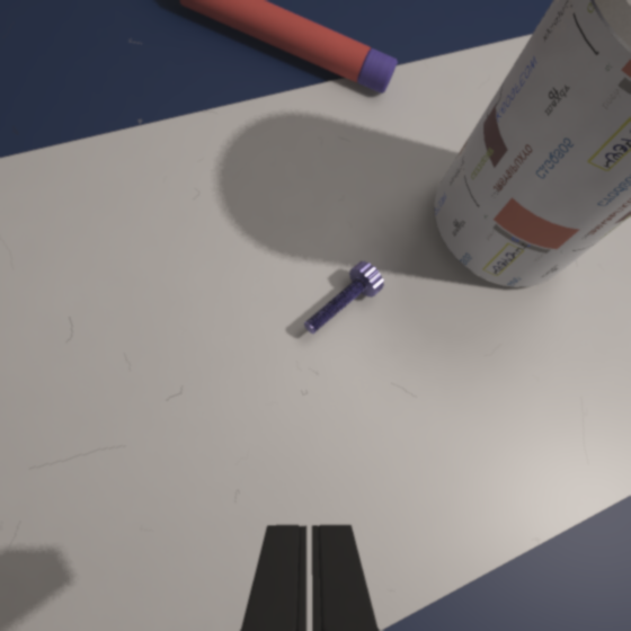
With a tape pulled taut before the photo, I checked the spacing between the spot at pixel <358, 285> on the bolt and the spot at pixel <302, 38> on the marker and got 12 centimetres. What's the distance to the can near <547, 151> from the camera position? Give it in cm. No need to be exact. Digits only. 17
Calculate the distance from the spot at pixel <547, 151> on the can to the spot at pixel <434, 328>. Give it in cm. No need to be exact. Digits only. 8
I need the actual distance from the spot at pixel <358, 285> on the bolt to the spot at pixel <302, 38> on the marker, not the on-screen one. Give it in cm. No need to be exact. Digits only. 12
